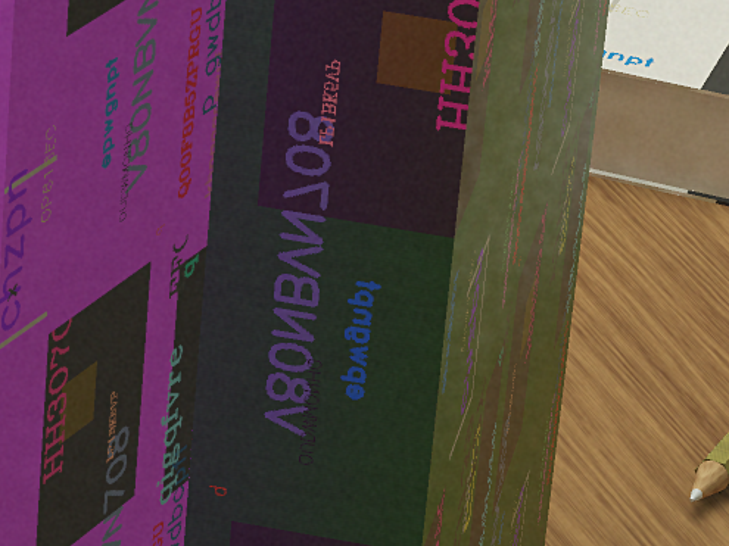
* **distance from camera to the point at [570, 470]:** 102 cm.
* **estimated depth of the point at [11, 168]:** 56.5 cm.
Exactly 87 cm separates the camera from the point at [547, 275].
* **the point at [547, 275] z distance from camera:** 87 cm.
